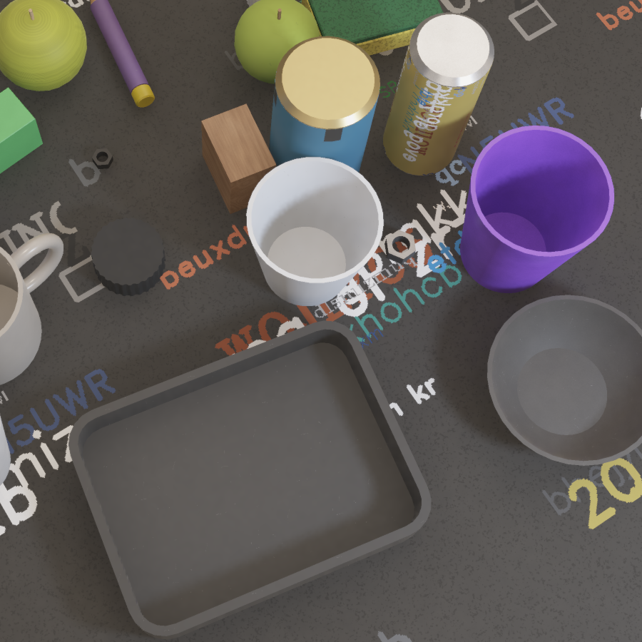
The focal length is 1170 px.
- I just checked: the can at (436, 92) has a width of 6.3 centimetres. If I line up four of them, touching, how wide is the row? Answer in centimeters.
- Going by the figure you gave, it's 25.2 centimetres.
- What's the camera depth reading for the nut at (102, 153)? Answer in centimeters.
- Measured from the camera, the nut at (102, 153) is 105.4 centimetres away.
